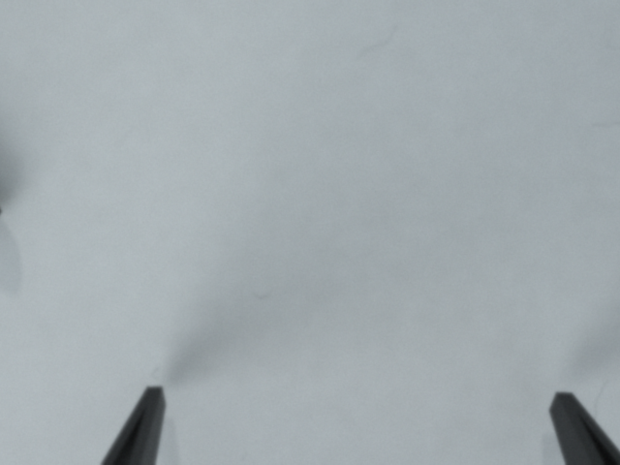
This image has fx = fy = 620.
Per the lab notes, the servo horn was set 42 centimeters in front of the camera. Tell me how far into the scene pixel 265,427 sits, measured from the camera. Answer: 11 centimeters
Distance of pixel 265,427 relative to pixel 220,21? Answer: 7 centimeters
